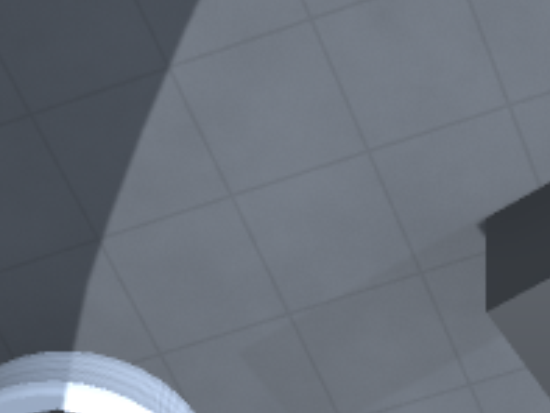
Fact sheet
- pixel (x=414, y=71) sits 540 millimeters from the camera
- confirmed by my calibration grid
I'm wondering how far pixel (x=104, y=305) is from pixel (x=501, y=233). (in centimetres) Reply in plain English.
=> Straight line: 16.4 cm.
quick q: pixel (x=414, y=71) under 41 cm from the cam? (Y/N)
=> N
